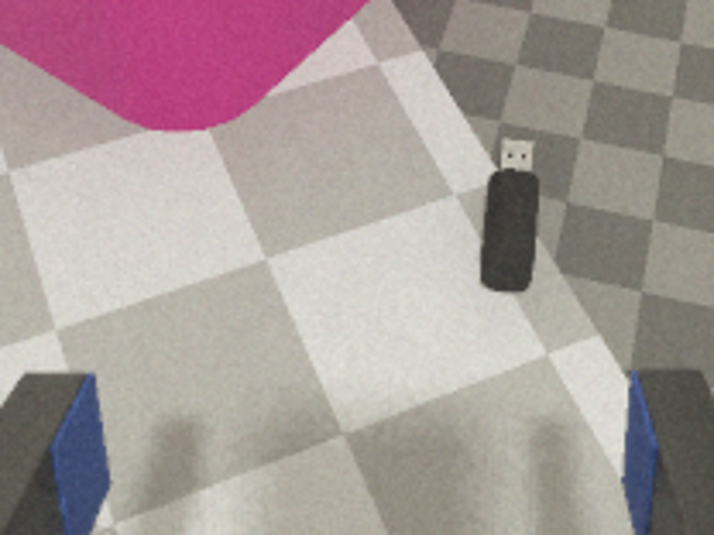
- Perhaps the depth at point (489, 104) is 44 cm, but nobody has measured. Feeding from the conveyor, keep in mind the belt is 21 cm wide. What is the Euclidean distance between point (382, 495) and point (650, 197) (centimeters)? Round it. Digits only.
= 11
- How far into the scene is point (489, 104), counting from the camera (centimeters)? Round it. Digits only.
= 32
